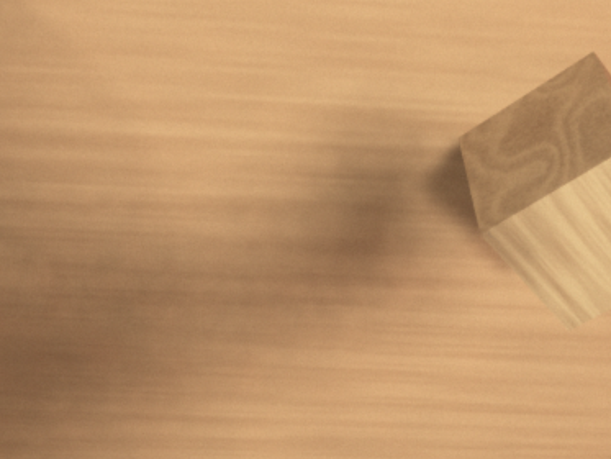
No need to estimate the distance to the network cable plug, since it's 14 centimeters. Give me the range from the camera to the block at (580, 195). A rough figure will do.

~22 centimeters.

